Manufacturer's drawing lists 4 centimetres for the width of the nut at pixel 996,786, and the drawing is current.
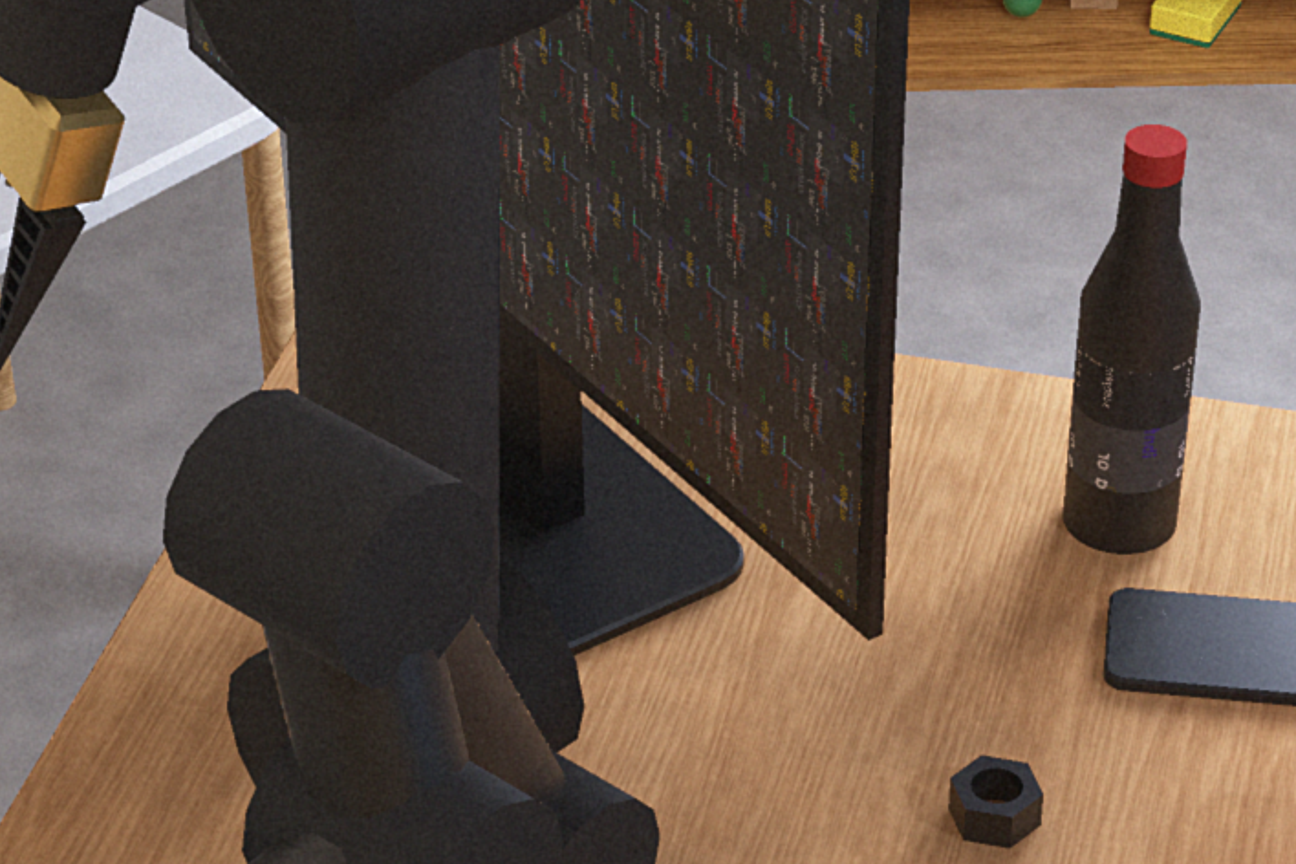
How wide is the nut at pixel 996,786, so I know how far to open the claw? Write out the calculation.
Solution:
True size = 4.0 cm (given)
No estimate is needed, so the answer is 4.0 cm.
